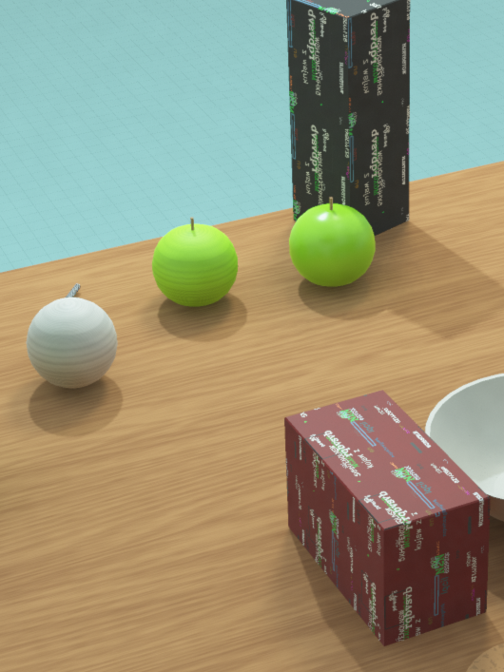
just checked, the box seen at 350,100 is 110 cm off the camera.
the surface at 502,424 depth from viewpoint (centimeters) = 93.8
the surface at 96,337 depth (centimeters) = 98.9
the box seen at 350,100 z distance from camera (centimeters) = 110
